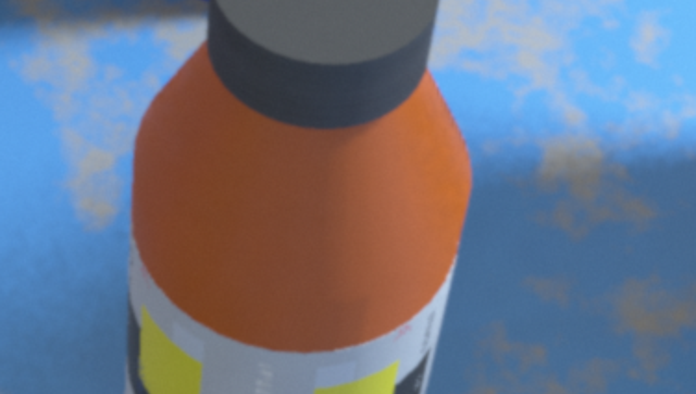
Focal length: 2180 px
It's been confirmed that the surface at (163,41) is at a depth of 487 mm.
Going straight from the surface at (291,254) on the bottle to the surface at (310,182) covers 12 mm.
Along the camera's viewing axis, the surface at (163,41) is 487 mm out.
